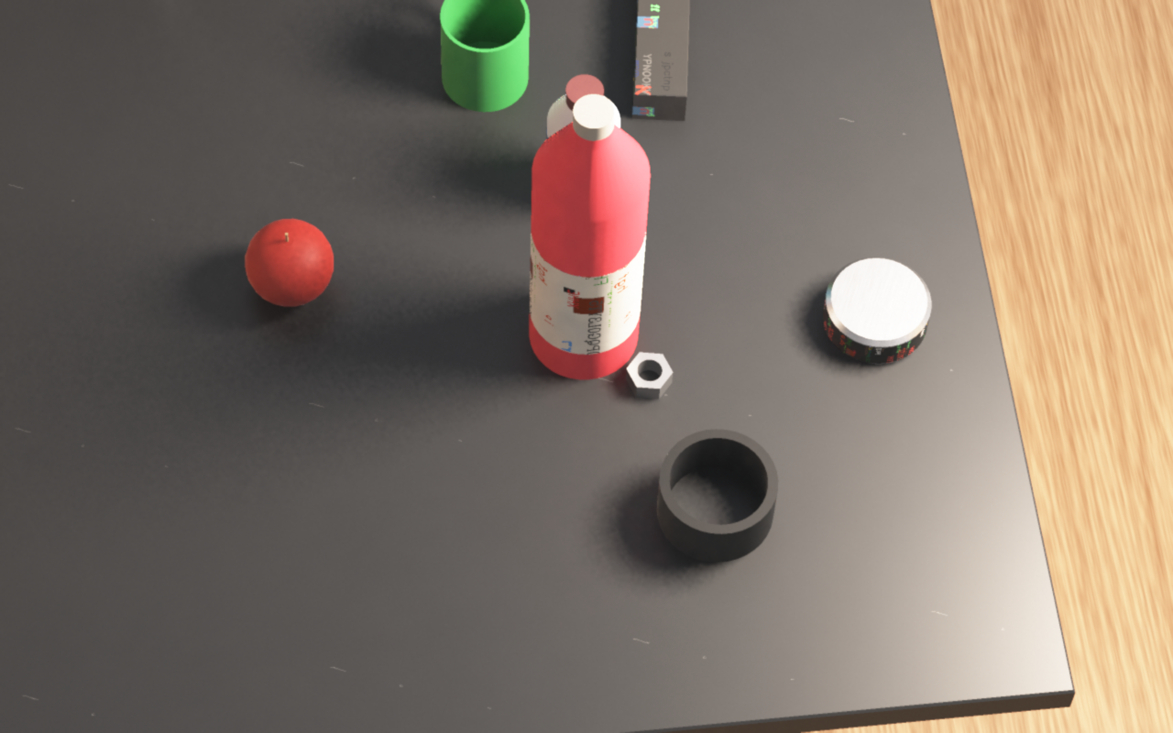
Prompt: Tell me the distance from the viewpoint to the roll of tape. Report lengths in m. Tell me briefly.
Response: The roll of tape sits about 2.49 m away.

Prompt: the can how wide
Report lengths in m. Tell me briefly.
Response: That'd be about 0.08 m.

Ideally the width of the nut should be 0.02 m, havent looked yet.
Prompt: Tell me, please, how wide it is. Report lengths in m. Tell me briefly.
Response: Maybe 0.04 m.

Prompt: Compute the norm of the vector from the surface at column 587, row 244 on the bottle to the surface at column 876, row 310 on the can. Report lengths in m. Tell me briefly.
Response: Looks like 0.29 m.

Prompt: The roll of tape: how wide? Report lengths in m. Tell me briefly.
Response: Probably around 0.09 m.

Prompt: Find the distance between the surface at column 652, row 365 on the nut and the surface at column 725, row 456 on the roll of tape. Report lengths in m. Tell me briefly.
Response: Approximately 0.11 m.

